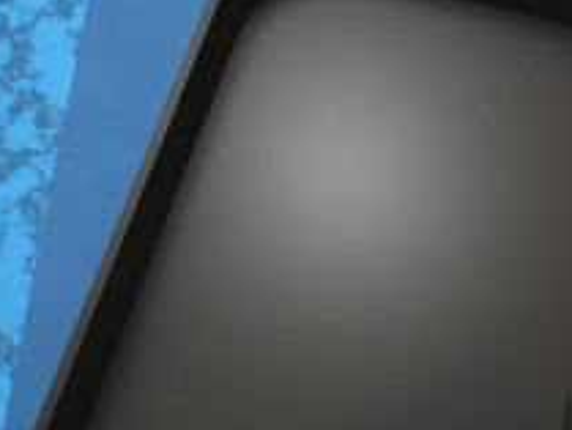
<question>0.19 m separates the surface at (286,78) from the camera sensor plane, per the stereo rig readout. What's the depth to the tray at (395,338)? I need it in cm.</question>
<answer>15.8 cm.</answer>
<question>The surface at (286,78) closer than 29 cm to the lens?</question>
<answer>Yes.</answer>
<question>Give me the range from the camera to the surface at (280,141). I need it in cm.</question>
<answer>18.4 cm.</answer>
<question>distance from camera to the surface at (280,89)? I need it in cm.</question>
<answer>18.9 cm.</answer>
